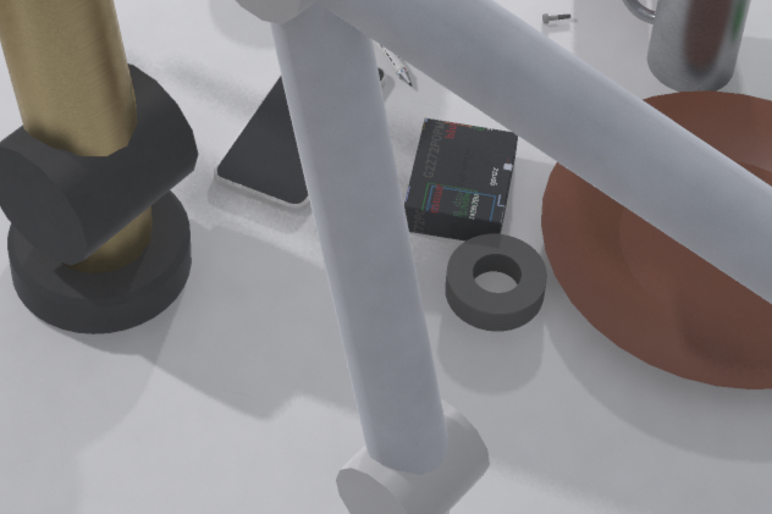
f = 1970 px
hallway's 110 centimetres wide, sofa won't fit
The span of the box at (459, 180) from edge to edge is 7 centimetres.
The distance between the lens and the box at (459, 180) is 133 centimetres.
